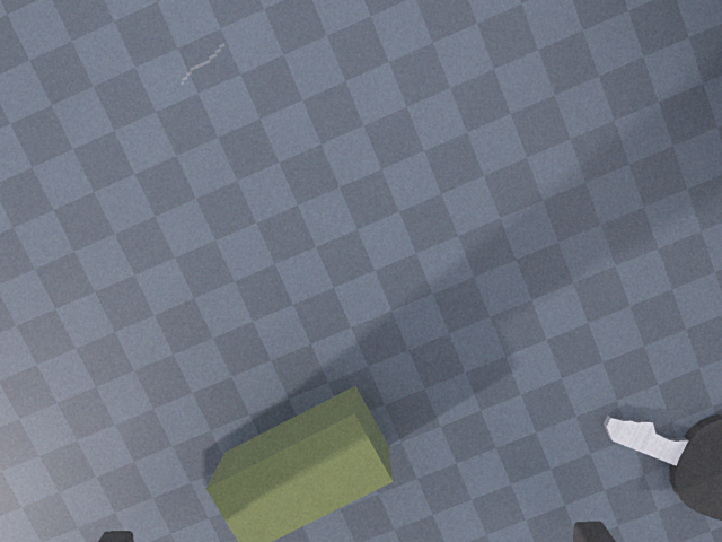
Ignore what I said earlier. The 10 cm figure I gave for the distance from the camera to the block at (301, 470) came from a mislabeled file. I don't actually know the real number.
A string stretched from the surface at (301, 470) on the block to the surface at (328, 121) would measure 8 cm.
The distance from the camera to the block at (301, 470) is 13 cm.
